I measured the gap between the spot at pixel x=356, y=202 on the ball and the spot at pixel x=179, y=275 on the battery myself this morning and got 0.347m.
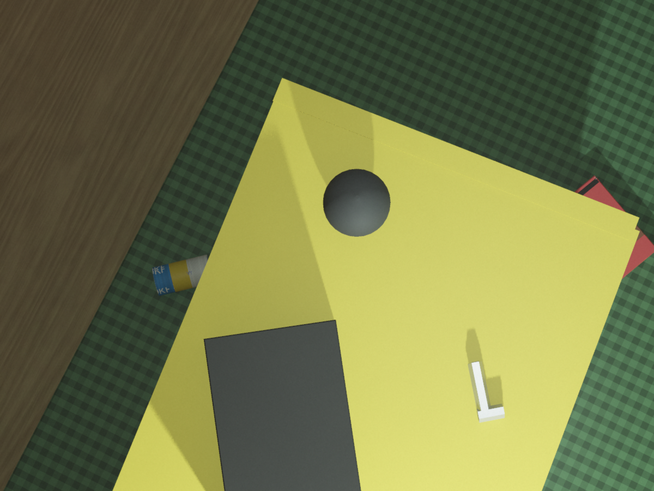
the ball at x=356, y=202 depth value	0.857m
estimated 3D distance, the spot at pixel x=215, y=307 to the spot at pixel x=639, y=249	0.405m
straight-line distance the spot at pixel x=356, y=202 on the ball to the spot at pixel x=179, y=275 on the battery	0.347m
